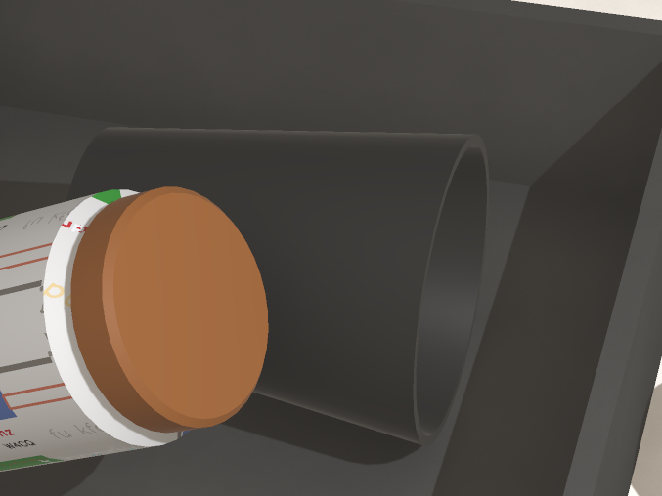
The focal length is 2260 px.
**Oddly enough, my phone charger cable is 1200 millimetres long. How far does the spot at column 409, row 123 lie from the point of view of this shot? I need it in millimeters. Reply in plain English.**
In camera coordinates, the spot at column 409, row 123 has a depth of 743 millimetres.

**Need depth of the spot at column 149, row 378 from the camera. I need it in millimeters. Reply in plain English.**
In camera coordinates, the spot at column 149, row 378 has a depth of 564 millimetres.

